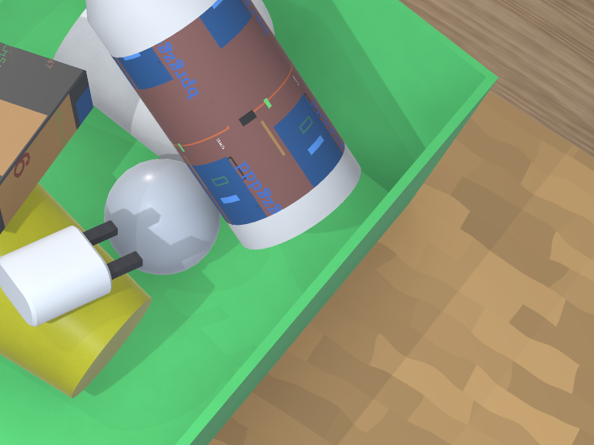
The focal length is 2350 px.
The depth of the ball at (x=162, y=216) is 1117 mm.
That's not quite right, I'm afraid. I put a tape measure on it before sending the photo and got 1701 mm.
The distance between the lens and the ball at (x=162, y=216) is 1701 mm.
